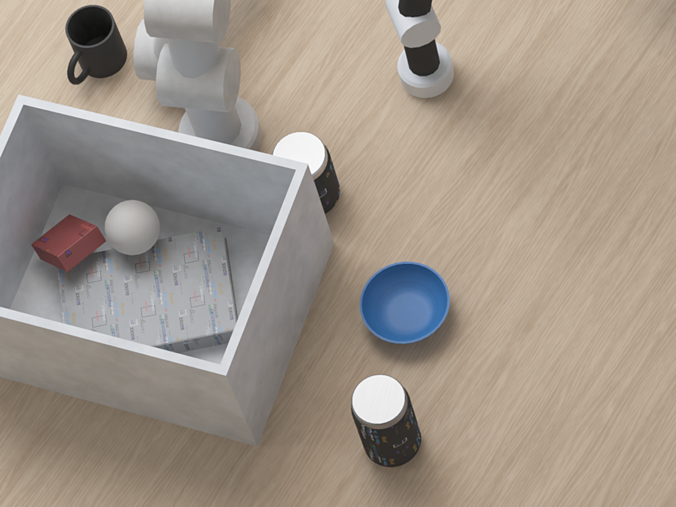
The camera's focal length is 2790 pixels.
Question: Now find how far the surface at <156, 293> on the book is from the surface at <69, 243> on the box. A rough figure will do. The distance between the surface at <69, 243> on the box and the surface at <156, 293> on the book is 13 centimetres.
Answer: From what you told me, 13 centimetres.

